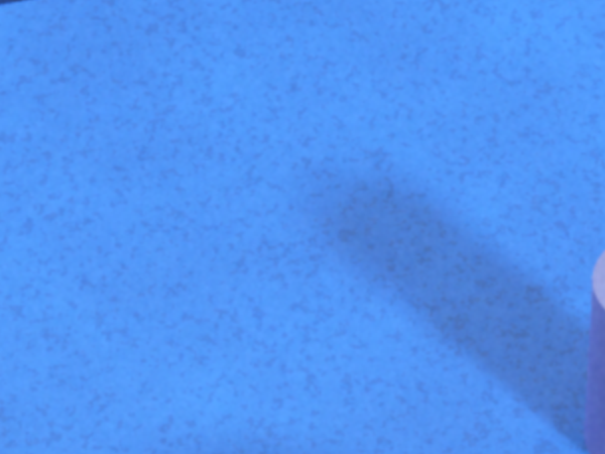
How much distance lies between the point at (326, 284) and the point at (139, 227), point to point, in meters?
0.04 m.
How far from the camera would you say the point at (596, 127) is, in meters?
0.97 m.
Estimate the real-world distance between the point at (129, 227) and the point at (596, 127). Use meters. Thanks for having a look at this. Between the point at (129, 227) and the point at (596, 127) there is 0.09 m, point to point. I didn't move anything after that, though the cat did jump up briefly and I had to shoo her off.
0.09 m.
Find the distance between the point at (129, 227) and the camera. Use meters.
0.9 m.
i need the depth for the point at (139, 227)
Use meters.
0.9 m.
